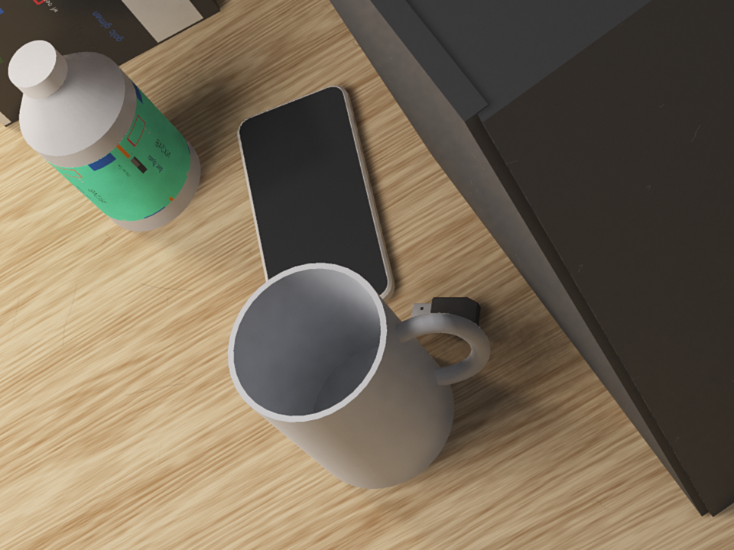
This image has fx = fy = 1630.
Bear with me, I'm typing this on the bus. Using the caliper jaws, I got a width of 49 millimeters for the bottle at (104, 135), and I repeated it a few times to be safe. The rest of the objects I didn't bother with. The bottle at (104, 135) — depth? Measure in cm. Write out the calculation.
Physical span ≈ 4.9 cm (your figure)
Edge pixels: (59, 172), (141, 90)
Apparent span = sqrt((141 - 59)^2 + (172 - 90)^2) = 116 px
Distance from the camera = focal length * physical span / apparent span = 1630 * 4.9 / 116 = 68.9 cm
